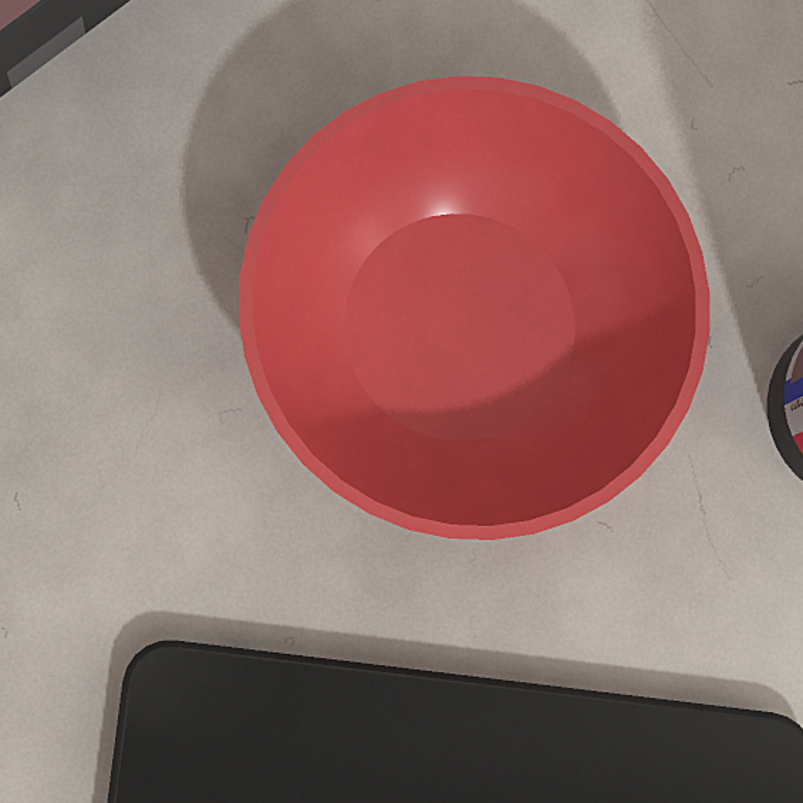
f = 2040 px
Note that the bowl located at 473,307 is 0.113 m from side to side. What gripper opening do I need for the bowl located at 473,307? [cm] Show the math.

Physical span = 11.3 cm (your figure)
Answer: 11.3 cm
